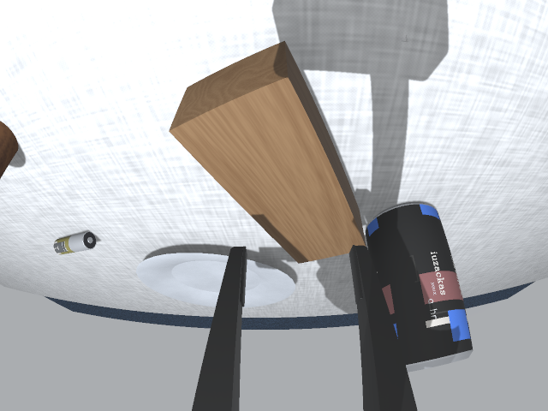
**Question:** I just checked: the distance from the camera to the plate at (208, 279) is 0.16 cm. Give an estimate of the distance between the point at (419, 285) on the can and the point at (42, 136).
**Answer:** Approx. 26.9 cm.

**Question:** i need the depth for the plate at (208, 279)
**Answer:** I think there's been a mix-up: it looks like 32.4 cm, not 0.16 cm.

